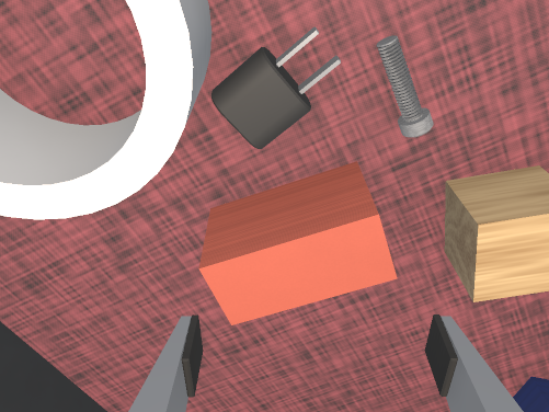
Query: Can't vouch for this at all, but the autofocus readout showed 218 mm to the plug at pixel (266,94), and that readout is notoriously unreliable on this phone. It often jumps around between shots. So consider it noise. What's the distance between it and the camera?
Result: 150 mm
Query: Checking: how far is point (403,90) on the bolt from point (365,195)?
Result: 41 mm
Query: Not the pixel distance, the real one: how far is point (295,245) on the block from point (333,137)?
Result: 50 mm
